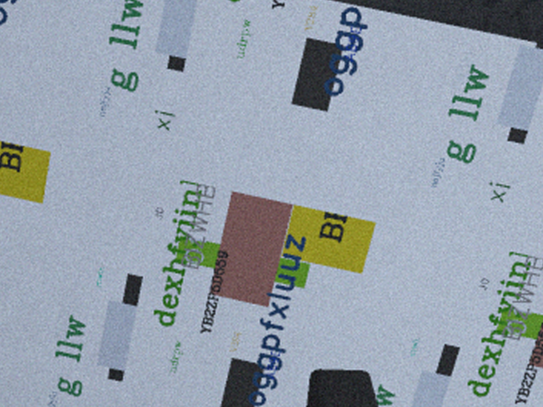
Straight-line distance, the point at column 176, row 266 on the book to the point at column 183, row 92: 3.4 cm.
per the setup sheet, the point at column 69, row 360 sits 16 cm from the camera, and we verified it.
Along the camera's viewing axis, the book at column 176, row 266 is 15.7 cm out.
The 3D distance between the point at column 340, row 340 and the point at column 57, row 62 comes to 7.7 cm.
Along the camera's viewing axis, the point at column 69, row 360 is 16 cm out.
